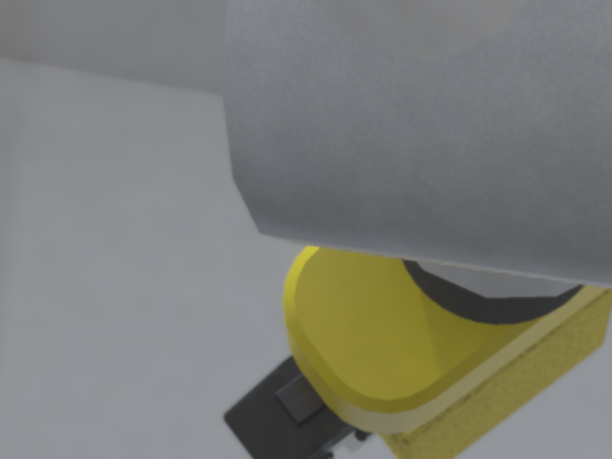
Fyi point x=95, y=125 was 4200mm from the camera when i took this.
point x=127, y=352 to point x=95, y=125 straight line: 933mm
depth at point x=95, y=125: 4200mm
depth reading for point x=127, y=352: 3330mm
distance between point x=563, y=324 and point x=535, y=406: 2480mm
